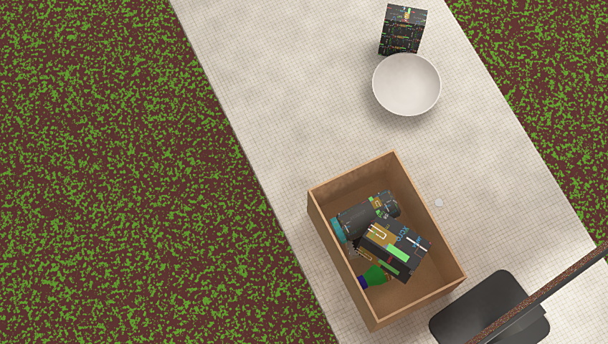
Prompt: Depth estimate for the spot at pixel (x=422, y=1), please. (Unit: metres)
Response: 1.92 meters.

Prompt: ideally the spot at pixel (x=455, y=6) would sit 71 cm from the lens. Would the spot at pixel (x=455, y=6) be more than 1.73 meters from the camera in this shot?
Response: Yes.

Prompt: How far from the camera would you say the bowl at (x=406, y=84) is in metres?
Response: 1.85 meters.

